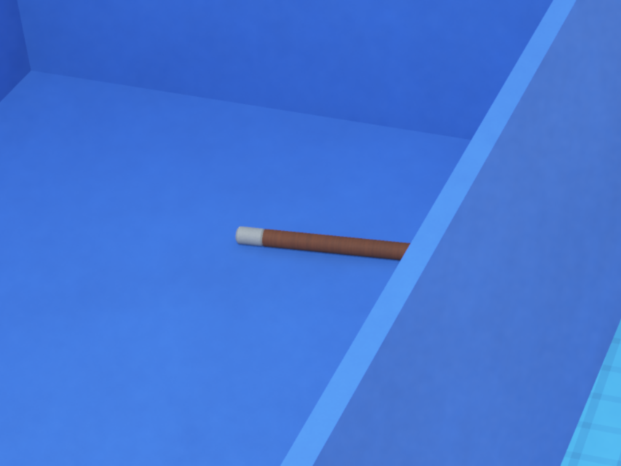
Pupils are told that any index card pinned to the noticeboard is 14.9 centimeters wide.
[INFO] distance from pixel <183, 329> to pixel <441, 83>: 20.8 centimeters.
